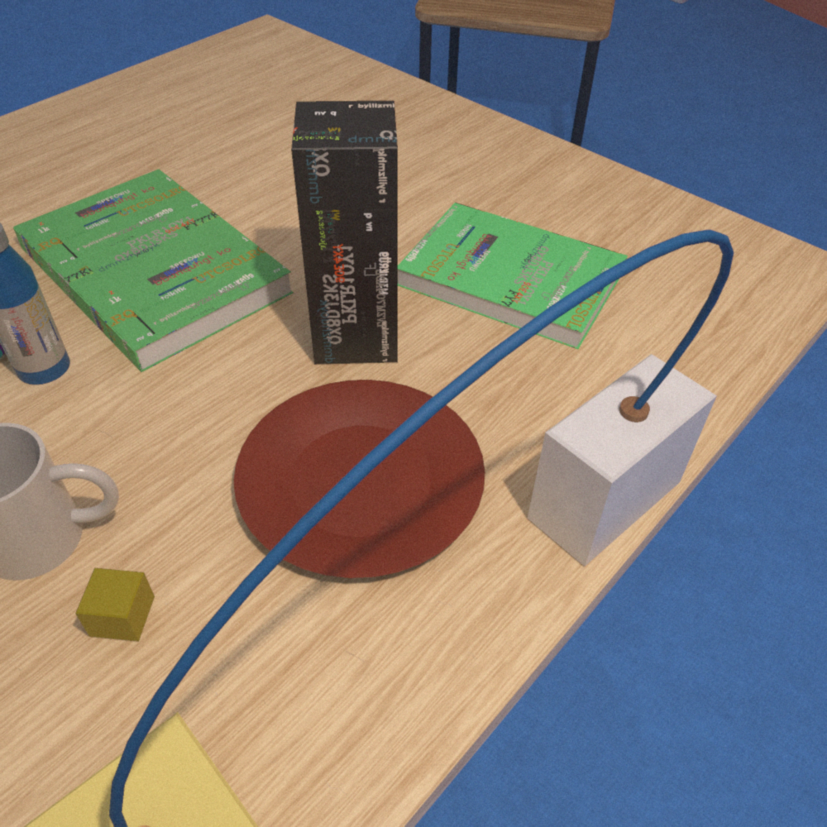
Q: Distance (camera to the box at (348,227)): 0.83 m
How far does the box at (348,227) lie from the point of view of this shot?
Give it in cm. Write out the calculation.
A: Depth = 83.0 cm, as given
Answer: 83.0 cm
